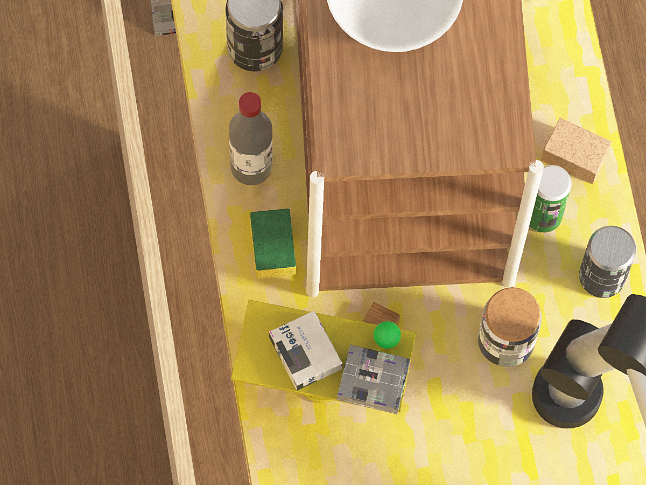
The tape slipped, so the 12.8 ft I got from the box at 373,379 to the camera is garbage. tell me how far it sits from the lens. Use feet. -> Looks like 12.1 ft.
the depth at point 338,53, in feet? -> Somewhere near 11.4 ft.
